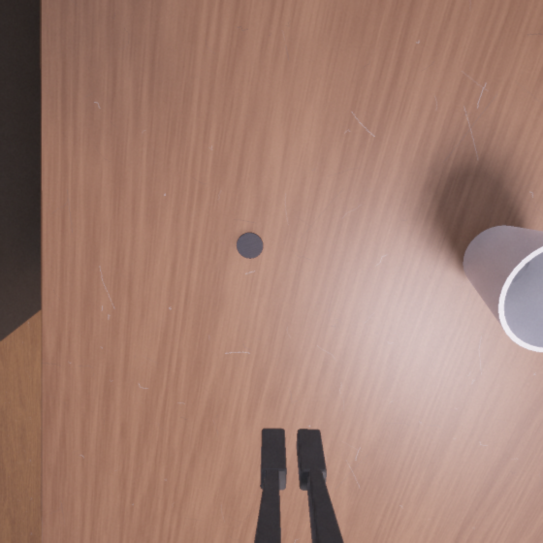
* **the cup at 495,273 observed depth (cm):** 25.9
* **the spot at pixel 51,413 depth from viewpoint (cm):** 37.6
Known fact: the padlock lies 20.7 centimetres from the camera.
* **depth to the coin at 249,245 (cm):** 31.6
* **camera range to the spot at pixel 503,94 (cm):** 27.9
